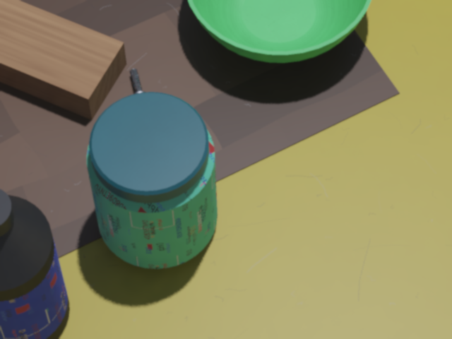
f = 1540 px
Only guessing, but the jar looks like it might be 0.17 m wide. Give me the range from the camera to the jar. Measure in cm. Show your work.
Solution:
True size: about 8.3 cm
Edge pixels: (90, 185), (216, 175)
Size in pixels = sqrt((216 - 90)^2 + (185 - 175)^2) = 126 px
Distance from the camera = focal length * true size / size in pixels = 1540 * 8.3 / 126 = 101.4 cm
